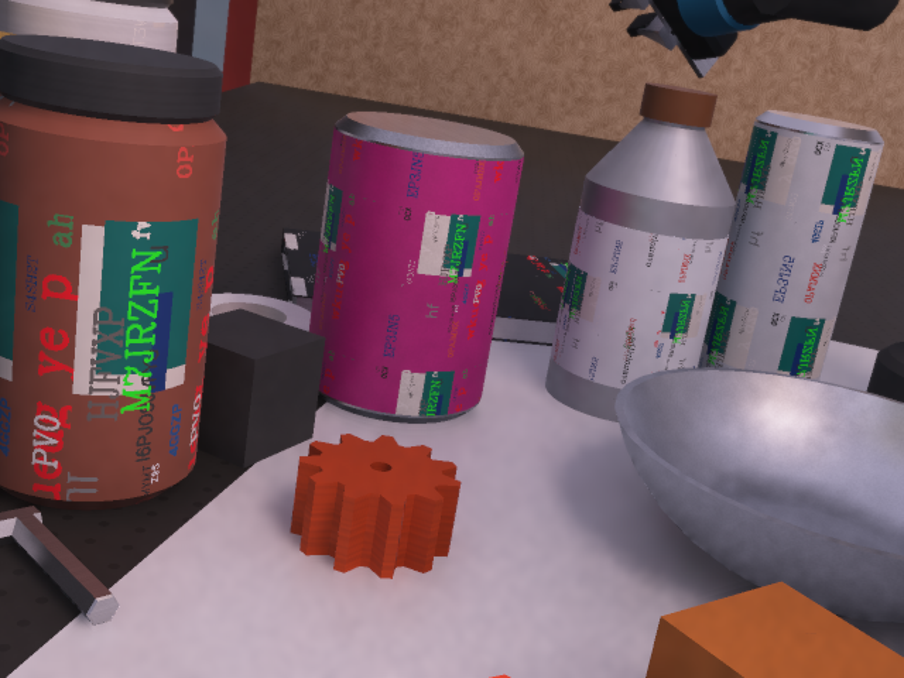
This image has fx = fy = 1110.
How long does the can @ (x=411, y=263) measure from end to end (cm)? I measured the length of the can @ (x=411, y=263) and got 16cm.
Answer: 16cm.
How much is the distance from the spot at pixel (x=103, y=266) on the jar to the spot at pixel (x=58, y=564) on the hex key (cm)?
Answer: It comes to 10.6cm.
